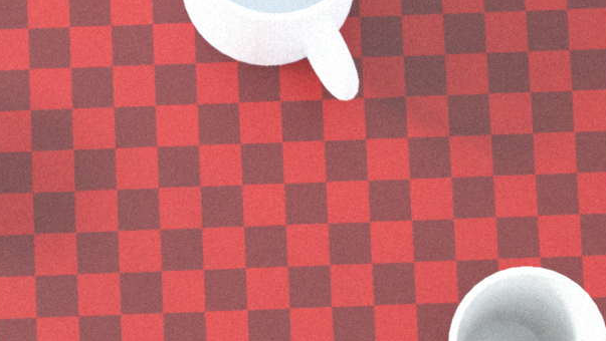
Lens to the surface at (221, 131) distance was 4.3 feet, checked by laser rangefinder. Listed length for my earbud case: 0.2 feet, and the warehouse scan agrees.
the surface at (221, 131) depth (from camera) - 4.3 feet.
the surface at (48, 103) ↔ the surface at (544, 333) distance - 0.8 feet.
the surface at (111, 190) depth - 4.3 feet.
